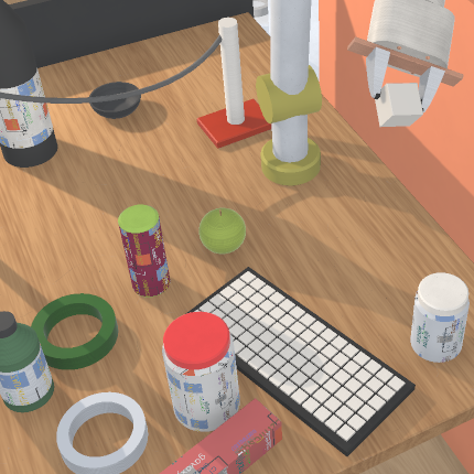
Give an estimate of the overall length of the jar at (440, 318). 0.12 meters.
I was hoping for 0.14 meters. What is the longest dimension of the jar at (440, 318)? 0.12 meters.
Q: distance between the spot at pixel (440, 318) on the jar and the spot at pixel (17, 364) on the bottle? 0.51 meters.
